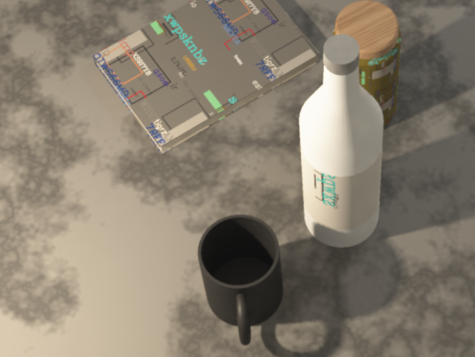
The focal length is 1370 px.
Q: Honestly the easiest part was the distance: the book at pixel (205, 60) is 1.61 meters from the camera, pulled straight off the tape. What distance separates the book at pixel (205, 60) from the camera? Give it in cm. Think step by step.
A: Depth ≈ 161.0 cm (given)
There's nothing to calculate: the depth is 161.0 cm.
